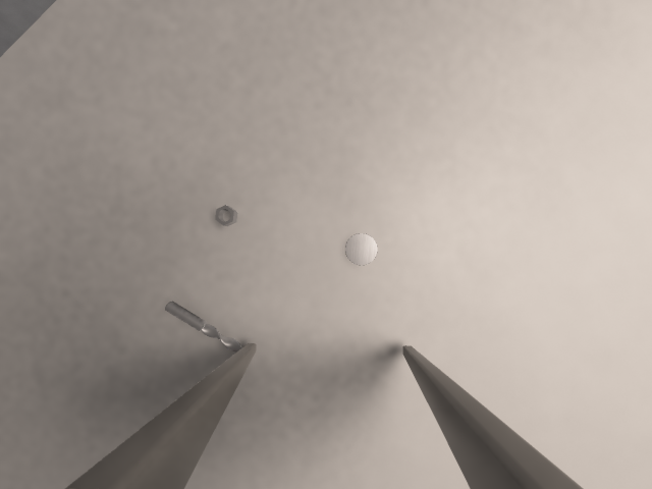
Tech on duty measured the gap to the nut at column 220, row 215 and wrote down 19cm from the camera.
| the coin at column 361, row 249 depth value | 19cm |
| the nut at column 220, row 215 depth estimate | 19cm |
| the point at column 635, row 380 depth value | 18cm |
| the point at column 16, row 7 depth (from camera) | 36cm |
